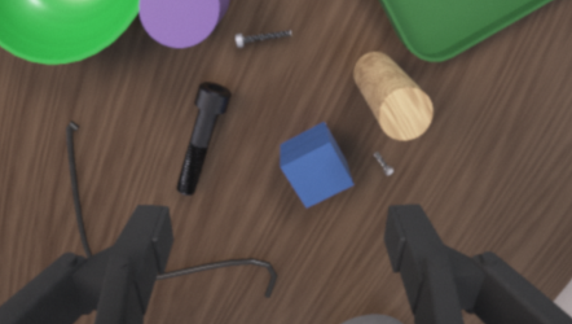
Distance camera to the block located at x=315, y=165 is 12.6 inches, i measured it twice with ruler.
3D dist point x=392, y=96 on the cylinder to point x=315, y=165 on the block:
3.6 inches
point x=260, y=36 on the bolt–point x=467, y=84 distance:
6.5 inches
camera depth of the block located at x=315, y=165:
12.6 inches
